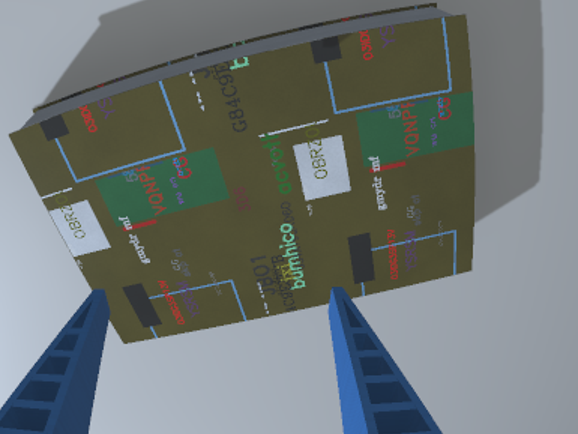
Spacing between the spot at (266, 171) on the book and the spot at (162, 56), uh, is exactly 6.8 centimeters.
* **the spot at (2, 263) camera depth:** 24.5 centimeters
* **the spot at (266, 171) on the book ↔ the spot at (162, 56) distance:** 6.8 centimeters
